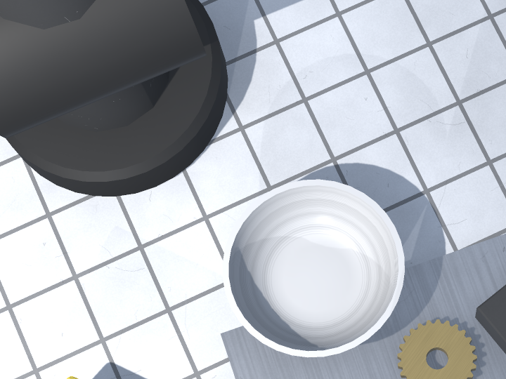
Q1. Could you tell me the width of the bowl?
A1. I'd put it at 86 millimeters.

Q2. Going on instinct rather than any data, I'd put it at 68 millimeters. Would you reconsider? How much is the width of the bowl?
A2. roughly 86 millimeters

